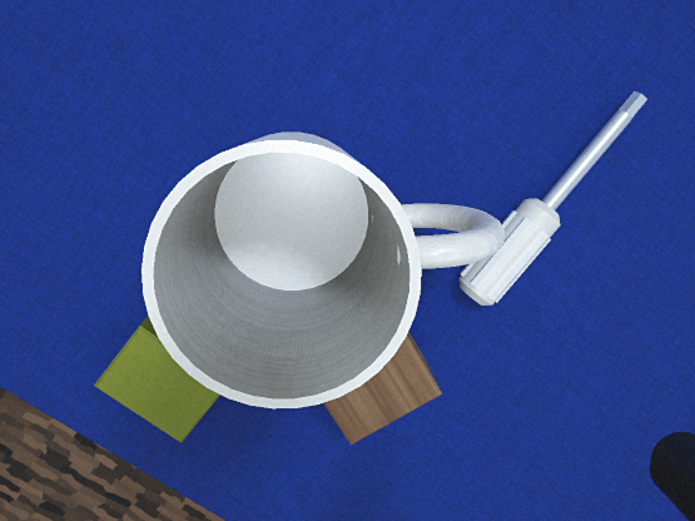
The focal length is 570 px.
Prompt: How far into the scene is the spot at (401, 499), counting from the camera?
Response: ~29.4 centimeters

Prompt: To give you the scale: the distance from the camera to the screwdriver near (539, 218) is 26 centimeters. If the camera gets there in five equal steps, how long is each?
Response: 5.2 centimeters

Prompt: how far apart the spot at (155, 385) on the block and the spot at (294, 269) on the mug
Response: ~8.5 centimeters

